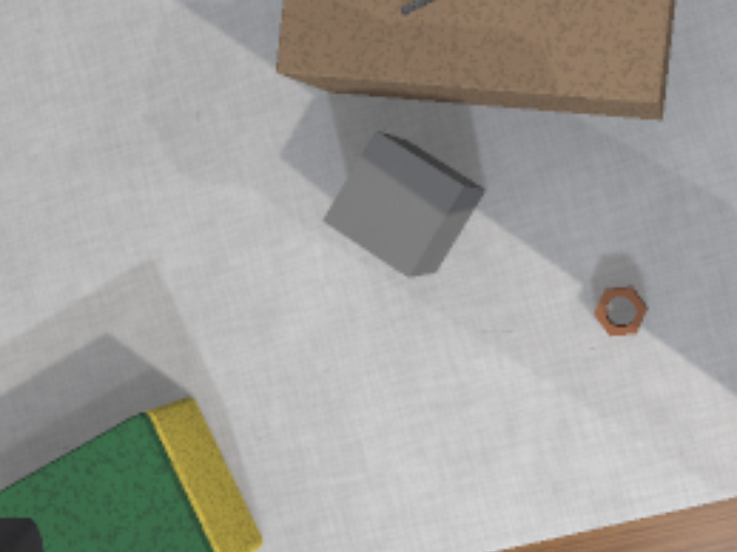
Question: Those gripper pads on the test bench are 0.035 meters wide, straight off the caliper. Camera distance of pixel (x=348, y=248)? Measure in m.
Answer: 0.36 meters

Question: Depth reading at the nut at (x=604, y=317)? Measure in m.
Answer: 0.322 meters

